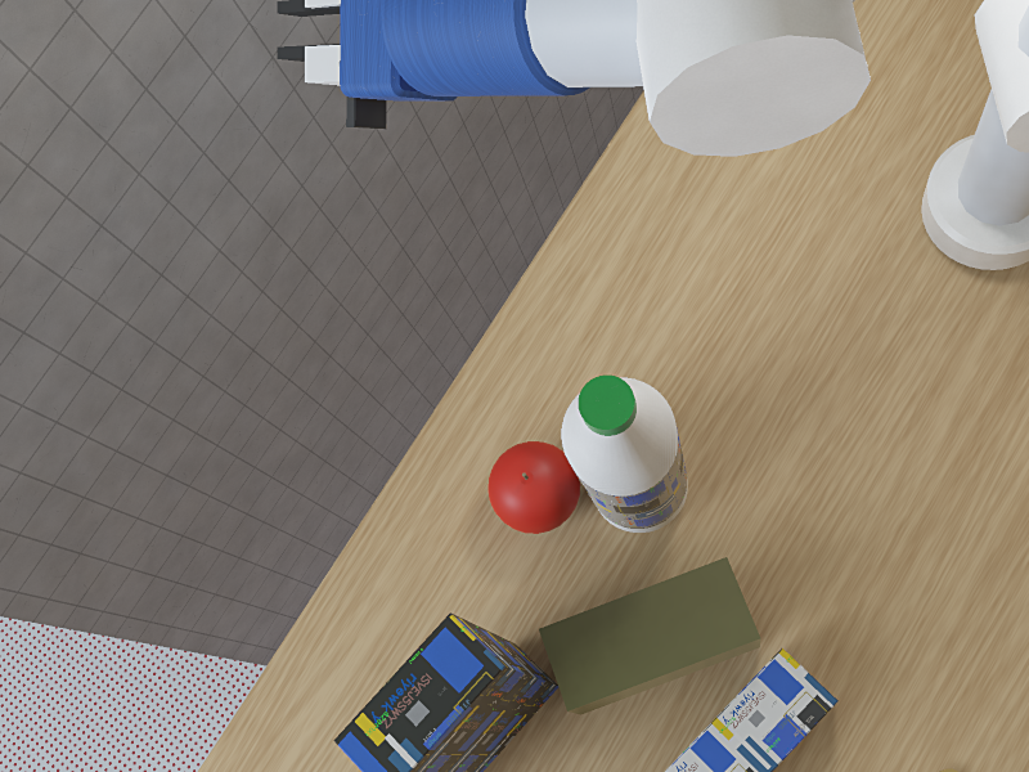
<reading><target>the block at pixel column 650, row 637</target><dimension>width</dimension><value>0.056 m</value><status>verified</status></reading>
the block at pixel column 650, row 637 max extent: 0.124 m.
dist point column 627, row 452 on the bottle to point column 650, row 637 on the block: 0.139 m.
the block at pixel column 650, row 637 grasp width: 0.056 m.
